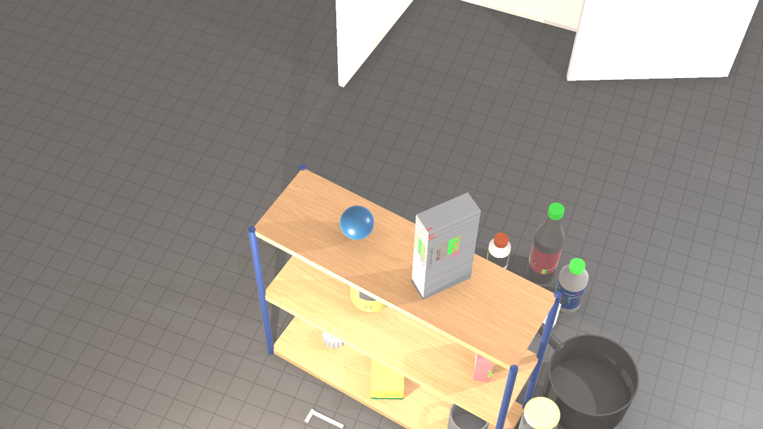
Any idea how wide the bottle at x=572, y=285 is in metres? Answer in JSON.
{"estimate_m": 0.06}

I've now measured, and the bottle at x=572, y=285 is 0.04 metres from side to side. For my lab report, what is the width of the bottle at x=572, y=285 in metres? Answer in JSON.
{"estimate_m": 0.04}

